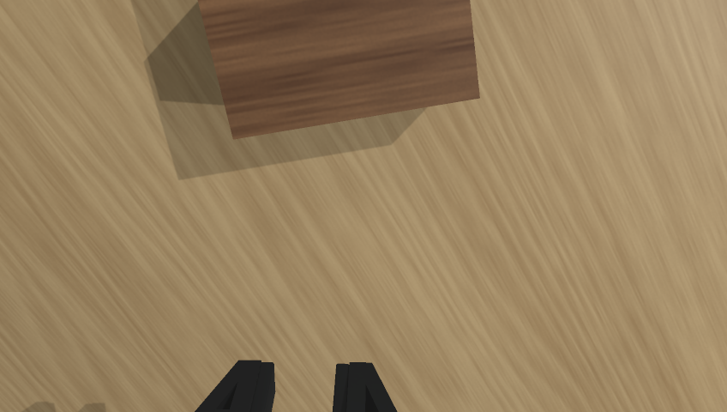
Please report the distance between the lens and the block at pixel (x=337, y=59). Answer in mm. around 179 millimetres
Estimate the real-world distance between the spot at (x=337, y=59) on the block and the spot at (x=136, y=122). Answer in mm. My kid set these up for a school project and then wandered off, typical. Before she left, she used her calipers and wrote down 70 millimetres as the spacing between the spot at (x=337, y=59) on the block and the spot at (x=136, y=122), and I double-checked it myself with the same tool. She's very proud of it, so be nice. 70 millimetres
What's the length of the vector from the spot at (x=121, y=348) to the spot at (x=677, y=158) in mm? around 189 millimetres
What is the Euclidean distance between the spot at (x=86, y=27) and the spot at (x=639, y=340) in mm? around 201 millimetres
